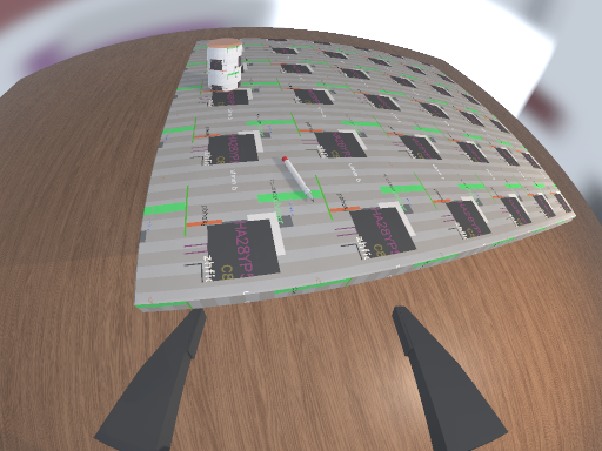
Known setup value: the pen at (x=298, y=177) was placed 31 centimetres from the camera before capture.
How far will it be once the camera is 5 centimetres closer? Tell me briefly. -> It works out to 26 centimetres.
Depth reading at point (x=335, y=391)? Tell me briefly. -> The distance from the camera to point (x=335, y=391) is 66.2 centimetres.
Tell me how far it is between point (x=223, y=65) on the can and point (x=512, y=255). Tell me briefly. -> Point (x=223, y=65) on the can and point (x=512, y=255) are 153.8 centimetres apart.
